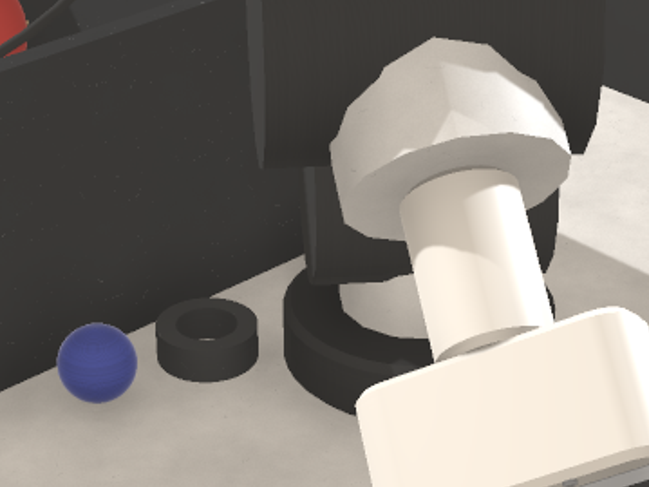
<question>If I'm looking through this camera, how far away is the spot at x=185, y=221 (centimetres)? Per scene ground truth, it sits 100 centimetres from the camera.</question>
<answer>The depth is 100 centimeters.</answer>
